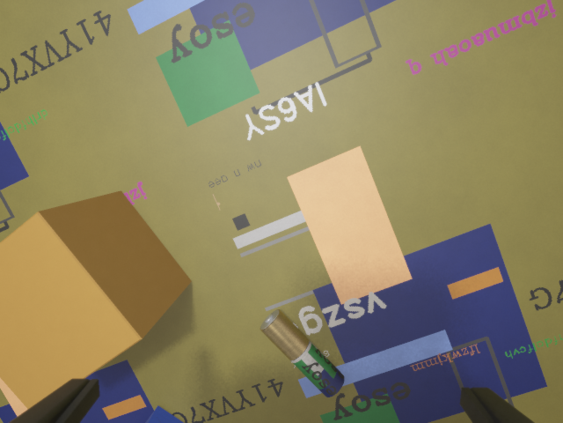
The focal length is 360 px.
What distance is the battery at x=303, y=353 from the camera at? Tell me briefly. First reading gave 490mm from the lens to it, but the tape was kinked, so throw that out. Looks like 183mm.
